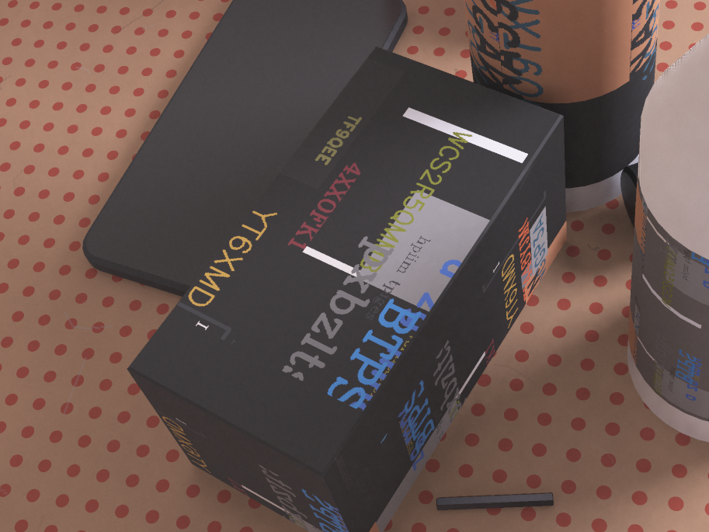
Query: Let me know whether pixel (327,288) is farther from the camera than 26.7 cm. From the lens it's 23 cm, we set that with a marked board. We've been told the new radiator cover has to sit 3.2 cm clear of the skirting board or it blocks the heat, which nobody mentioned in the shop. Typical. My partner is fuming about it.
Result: nope
